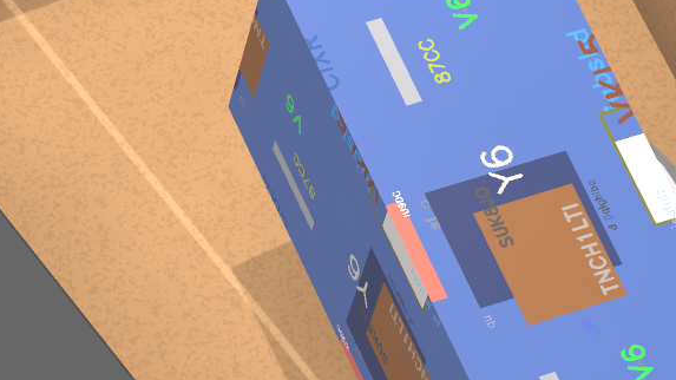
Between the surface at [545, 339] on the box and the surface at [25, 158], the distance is 0.21 m.
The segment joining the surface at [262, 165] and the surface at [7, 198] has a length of 0.09 m.
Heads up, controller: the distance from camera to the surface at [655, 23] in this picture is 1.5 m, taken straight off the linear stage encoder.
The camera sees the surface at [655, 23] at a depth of 1.5 m.
